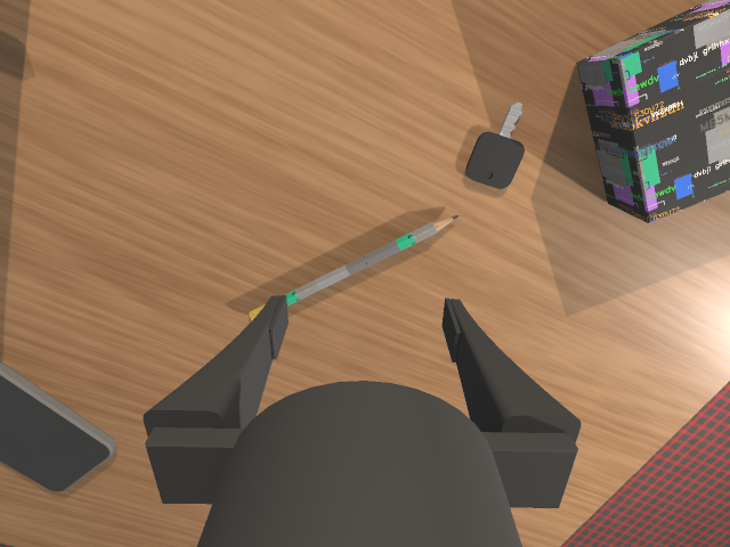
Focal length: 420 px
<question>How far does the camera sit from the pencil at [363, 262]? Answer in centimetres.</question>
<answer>25.5</answer>
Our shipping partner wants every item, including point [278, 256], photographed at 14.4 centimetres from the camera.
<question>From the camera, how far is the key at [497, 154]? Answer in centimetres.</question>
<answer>23.3</answer>
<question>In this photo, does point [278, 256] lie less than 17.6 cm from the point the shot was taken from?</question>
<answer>No.</answer>
